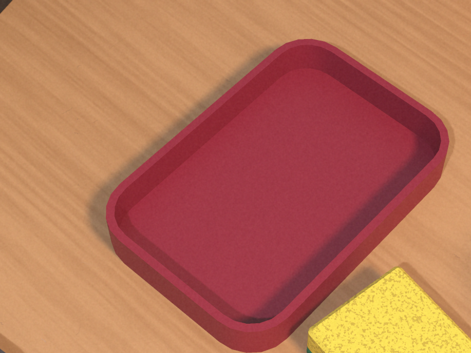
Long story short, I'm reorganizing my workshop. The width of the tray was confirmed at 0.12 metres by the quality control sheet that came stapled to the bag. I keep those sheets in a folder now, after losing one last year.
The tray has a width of 0.12 metres.
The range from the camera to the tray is 0.59 metres.
